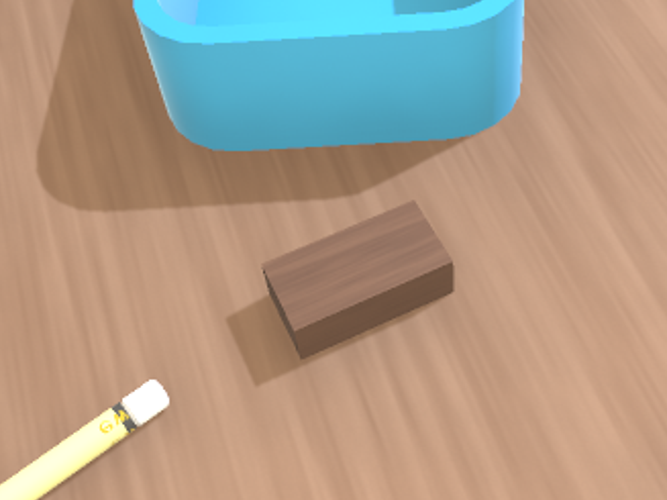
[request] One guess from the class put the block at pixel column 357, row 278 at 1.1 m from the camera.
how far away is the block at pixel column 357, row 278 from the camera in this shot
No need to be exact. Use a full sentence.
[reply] The range from the camera to the block at pixel column 357, row 278 is 0.28 m.
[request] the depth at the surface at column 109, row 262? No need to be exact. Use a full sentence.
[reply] The camera depth at the surface at column 109, row 262 is 0.31 m.
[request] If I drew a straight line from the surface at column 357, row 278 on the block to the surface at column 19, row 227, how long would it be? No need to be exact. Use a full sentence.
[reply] Taking depth into account, the surface at column 357, row 278 on the block and the surface at column 19, row 227 are 0.11 m apart.
